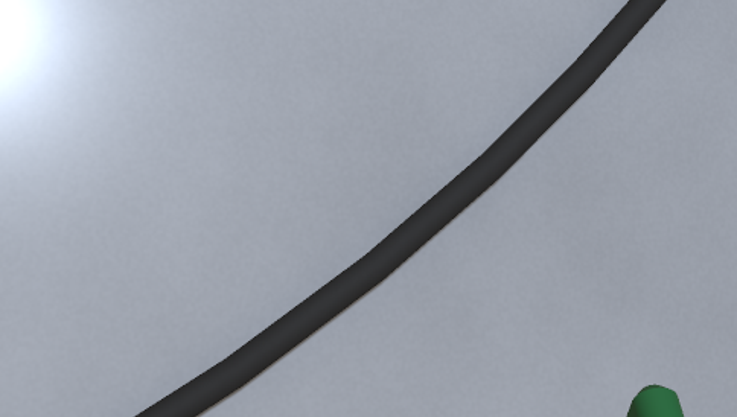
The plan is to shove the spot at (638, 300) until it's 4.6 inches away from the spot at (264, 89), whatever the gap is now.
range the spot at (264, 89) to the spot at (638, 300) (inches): 2.6
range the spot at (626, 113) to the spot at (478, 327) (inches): 1.7
